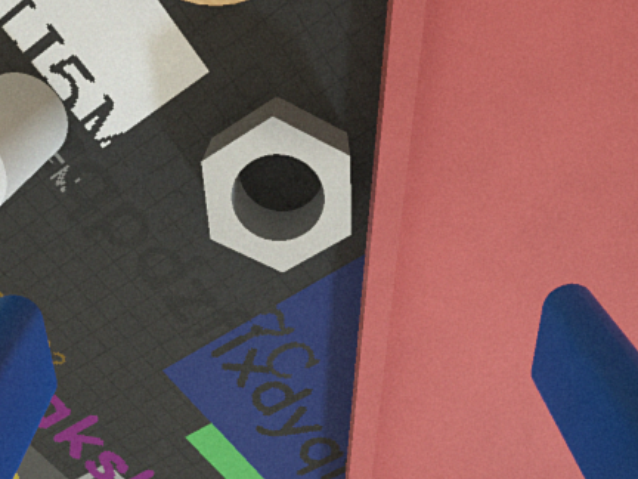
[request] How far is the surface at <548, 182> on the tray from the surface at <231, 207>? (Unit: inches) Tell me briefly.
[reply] Approximately 3.6 in.
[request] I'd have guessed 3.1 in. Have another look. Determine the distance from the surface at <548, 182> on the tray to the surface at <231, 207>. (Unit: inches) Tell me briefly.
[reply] approx 3.6 in
